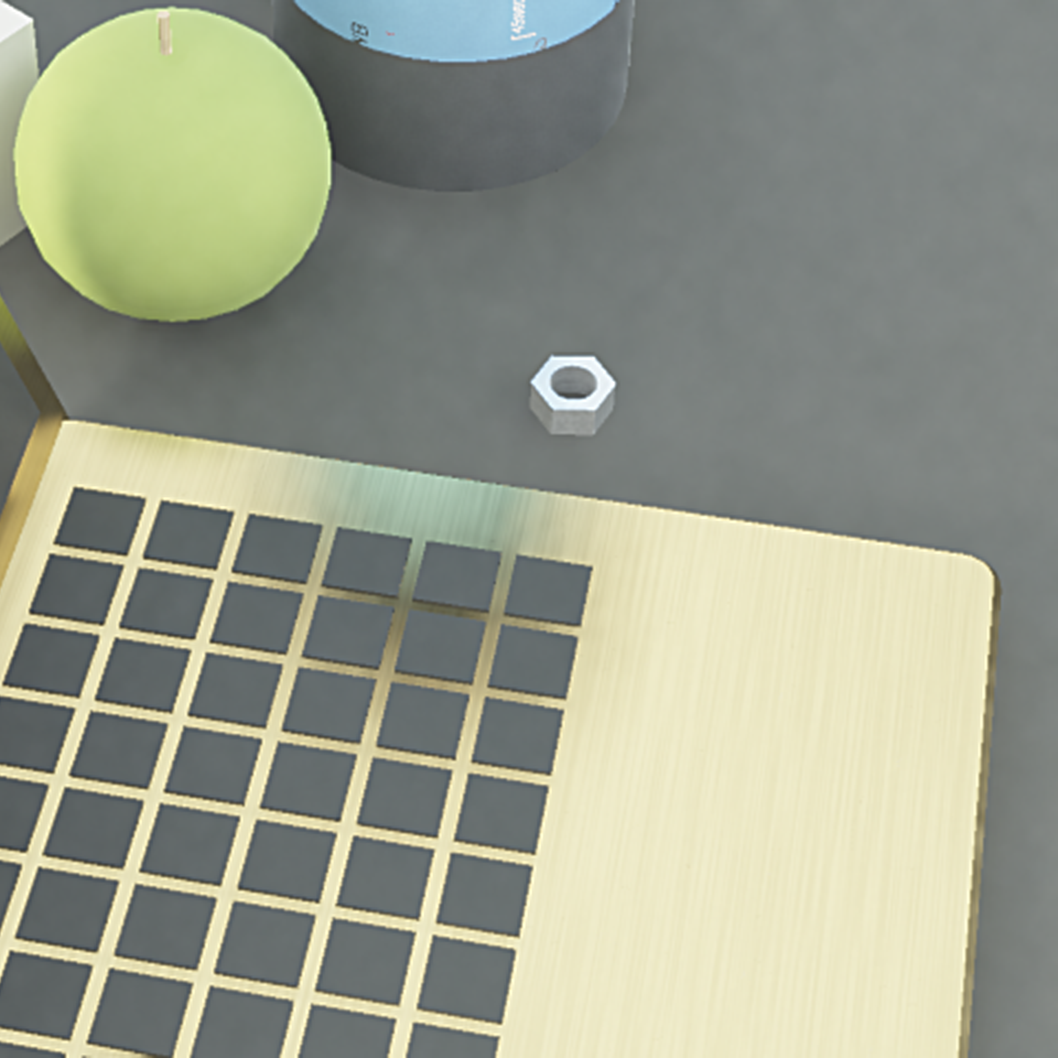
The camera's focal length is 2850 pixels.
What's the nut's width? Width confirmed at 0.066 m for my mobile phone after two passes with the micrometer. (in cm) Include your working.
Distance ≈ 62.6 cm
Opposite edges: (532, 395), (613, 395)
Apparent size = 613 - 532 = 81 px
True size = distance · apparent size / focal length = 62.6 · 81 / 2850 = 1.8 cm
